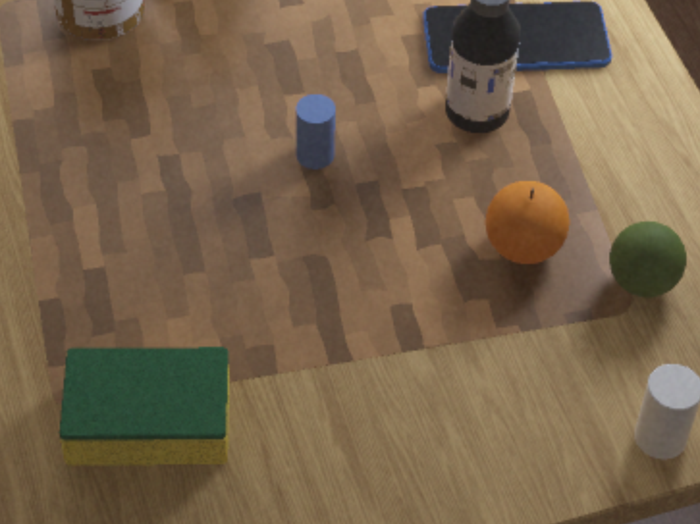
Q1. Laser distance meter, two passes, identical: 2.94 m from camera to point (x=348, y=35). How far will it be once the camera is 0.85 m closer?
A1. 2.09 m

